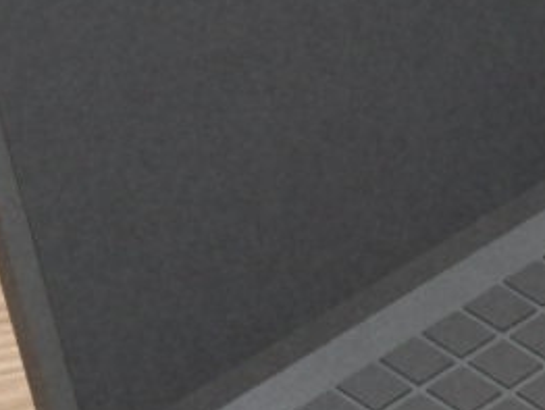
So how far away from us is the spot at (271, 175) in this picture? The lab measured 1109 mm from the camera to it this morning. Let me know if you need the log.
1109 mm
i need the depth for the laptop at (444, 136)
about 1158 mm
